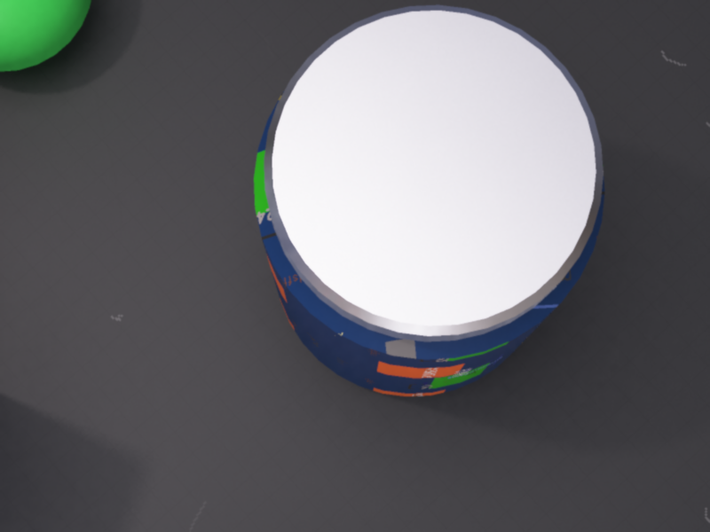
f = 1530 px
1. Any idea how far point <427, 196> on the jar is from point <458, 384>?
11cm
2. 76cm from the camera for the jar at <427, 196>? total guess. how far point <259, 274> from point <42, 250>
6.7cm
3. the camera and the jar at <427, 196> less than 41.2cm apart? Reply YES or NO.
YES
